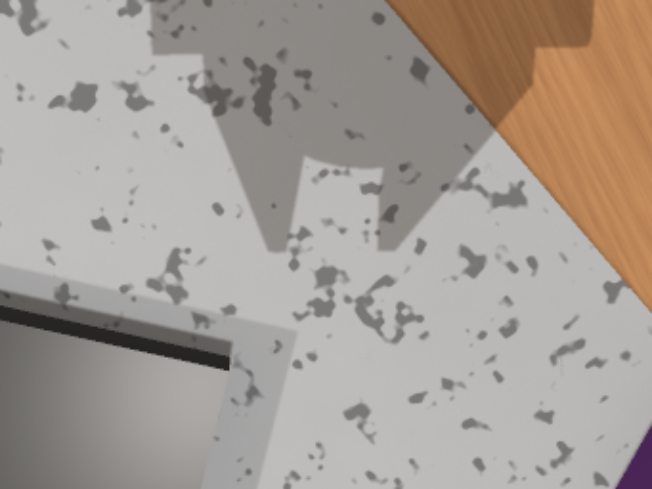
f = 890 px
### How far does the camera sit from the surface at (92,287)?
Measured from the camera, the surface at (92,287) is 8.2 inches away.

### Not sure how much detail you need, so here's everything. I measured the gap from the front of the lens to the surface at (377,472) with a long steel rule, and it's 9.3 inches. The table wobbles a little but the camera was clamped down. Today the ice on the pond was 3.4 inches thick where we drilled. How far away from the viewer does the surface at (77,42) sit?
Measured from the camera, the surface at (77,42) is 8.1 inches away.

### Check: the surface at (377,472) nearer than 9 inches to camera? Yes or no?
no

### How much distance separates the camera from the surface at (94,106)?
The camera is separated from the surface at (94,106) by 8.2 inches.

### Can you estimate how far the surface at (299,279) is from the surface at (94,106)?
Between the surface at (94,106) and the surface at (299,279), the distance is 2.6 inches.

